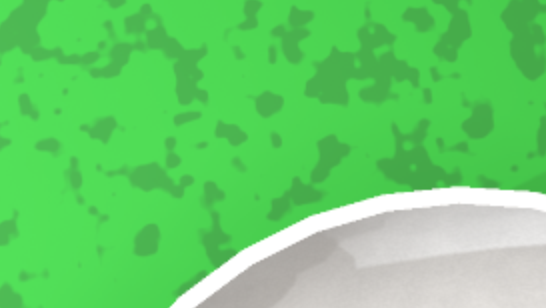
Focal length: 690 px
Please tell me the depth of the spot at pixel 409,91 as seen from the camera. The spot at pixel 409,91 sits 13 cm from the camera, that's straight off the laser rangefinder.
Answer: 13 cm.
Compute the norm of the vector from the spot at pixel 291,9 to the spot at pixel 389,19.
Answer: 1.9 cm.
